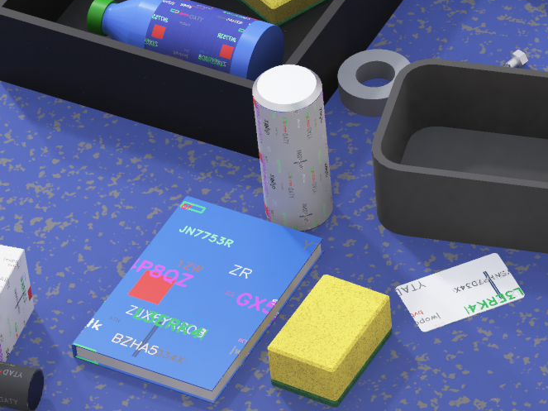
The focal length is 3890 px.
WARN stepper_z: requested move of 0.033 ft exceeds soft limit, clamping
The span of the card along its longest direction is 0.3 ft.
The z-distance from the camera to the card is 9.7 ft.
